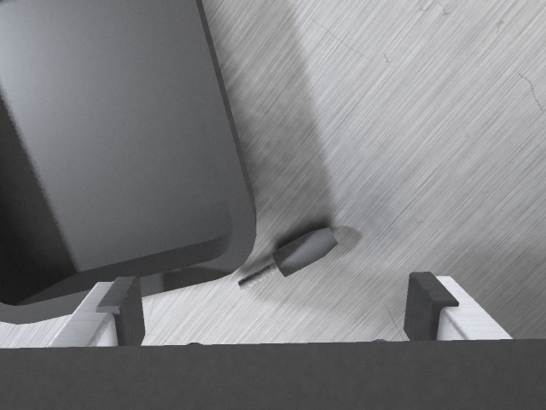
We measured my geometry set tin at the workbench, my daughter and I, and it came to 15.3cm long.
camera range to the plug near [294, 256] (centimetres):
14.9
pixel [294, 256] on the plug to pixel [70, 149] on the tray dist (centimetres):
9
